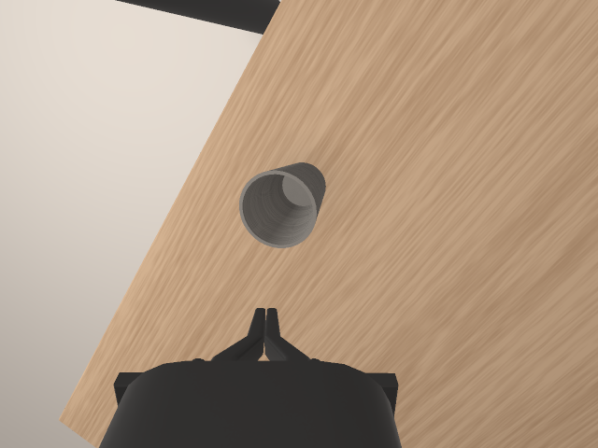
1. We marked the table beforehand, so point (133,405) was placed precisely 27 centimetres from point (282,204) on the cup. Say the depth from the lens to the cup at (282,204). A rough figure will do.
36 centimetres
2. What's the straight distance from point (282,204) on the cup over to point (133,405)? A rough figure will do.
27 centimetres
